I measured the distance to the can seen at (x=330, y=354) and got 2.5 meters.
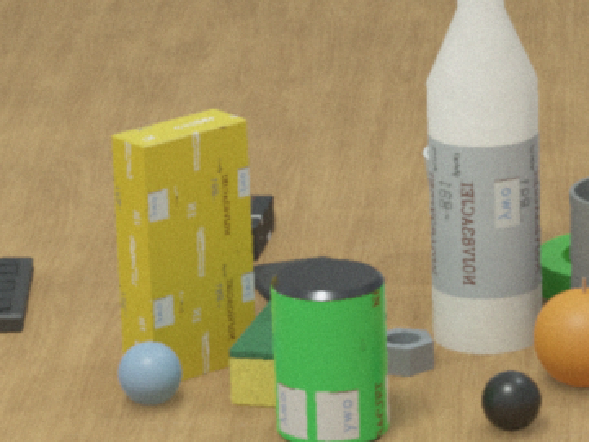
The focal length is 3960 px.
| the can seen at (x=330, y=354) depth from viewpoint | 2.5 meters |
